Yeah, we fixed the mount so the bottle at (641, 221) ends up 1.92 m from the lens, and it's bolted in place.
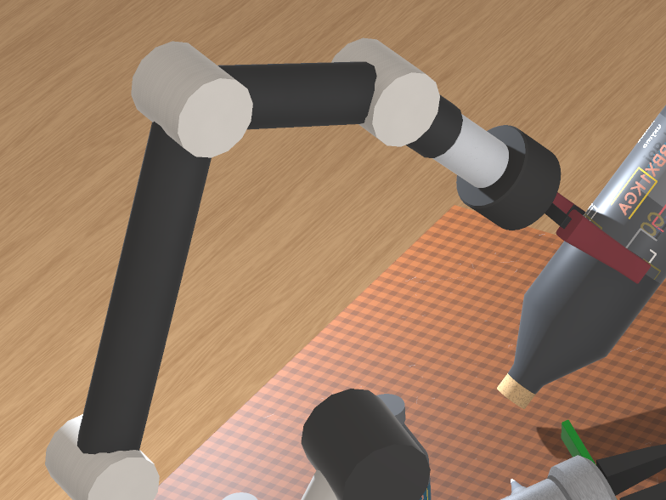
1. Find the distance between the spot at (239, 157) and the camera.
about 3.44 m
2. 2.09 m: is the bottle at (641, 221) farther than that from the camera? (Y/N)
N
